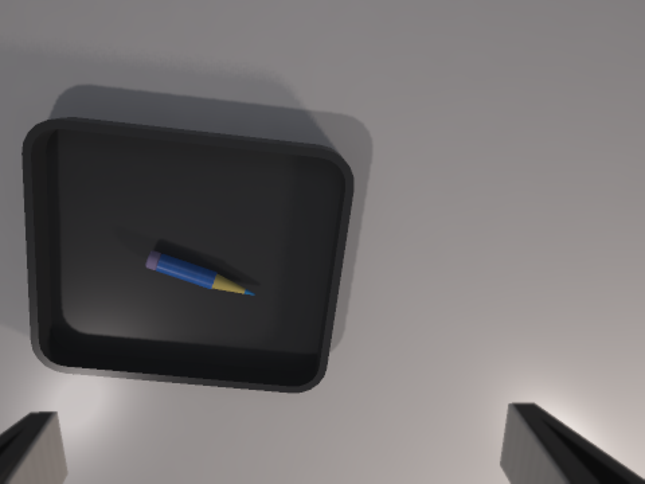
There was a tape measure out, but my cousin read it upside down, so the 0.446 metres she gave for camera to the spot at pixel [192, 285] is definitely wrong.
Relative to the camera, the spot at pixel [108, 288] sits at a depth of 0.387 metres.
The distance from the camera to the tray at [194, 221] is 0.376 metres.
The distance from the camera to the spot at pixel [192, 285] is 0.391 metres.
